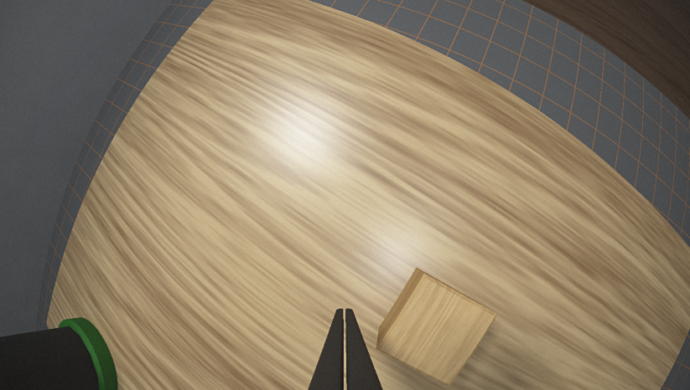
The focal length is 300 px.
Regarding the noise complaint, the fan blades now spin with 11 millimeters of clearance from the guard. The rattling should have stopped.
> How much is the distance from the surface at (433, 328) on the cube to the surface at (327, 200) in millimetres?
96
